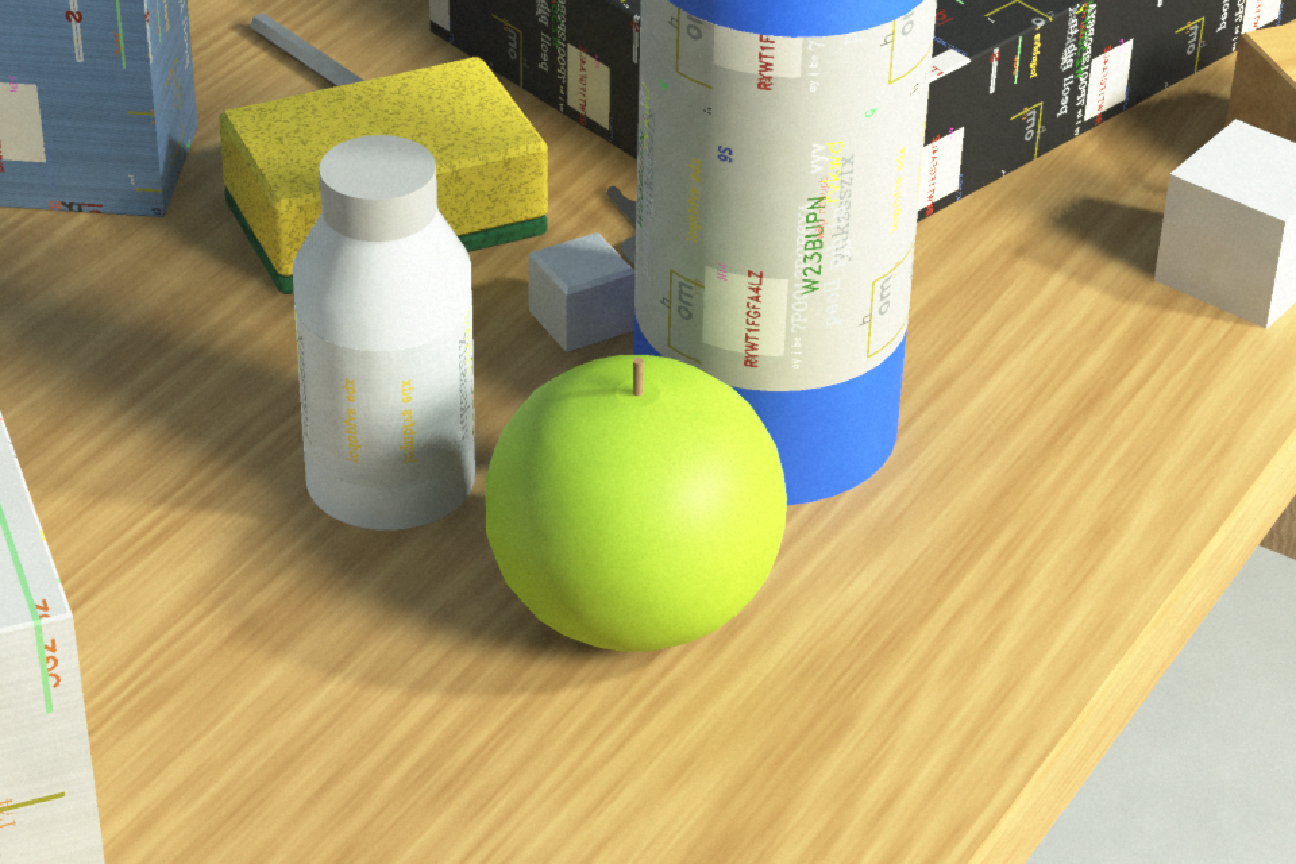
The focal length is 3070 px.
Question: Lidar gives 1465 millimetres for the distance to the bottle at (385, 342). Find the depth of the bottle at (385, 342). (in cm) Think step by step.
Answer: Distance = 146.5 cm (given)
So the depth is 146.5 cm.
